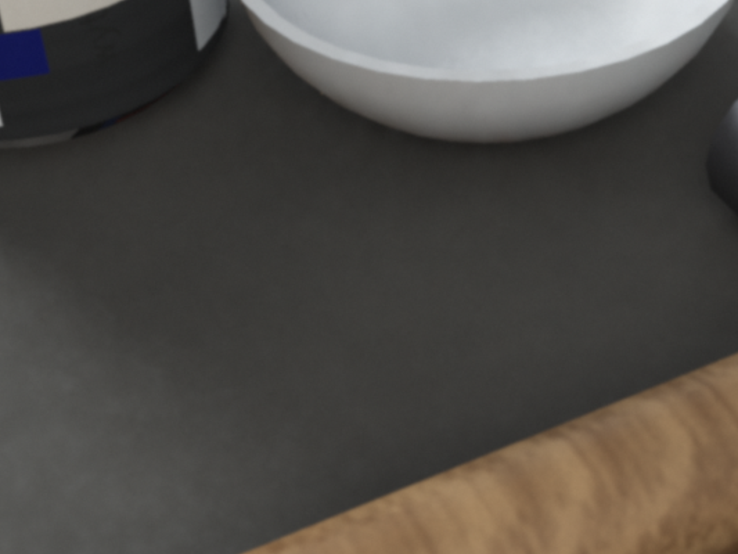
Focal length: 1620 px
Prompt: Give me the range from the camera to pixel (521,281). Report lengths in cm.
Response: 26.2 centimeters

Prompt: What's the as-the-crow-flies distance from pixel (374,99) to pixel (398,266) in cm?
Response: 2.8 centimeters

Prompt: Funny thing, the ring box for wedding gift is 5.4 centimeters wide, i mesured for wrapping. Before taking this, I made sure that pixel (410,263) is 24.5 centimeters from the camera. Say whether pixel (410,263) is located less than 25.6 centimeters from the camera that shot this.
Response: yes

